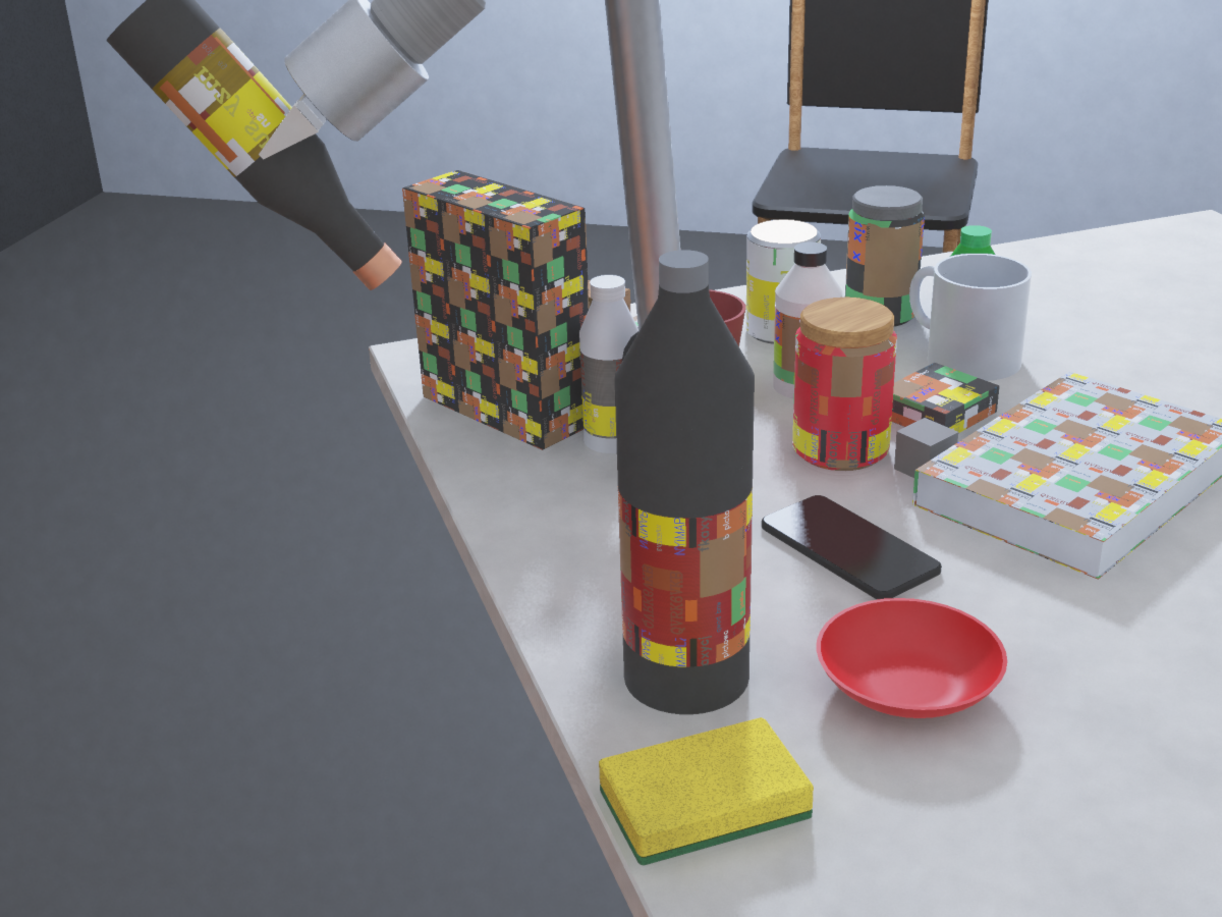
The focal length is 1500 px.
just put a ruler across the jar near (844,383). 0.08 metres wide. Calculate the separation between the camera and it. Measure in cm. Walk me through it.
Physical size ≈ 8.0 cm (as stated)
Edges: (794, 382), (893, 385)
Size in pixels = √((893 − 794)² + (385 − 382)²) = 99 px
Depth = focal length × physical size / size in pixels = 1500 × 8.0 / 99 = 121.2 cm
